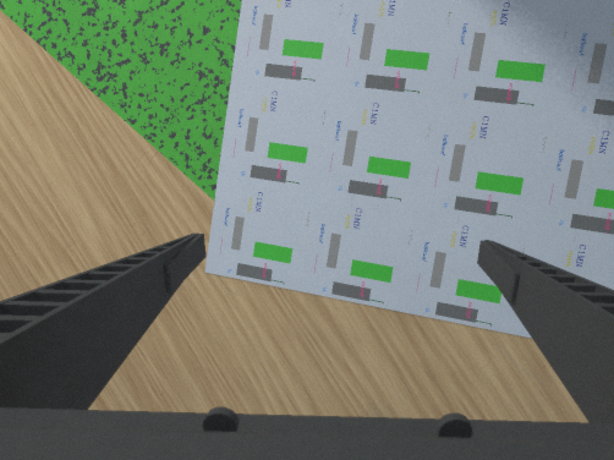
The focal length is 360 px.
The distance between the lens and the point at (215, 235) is 21.3 cm.
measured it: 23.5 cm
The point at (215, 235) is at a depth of 23.5 cm.
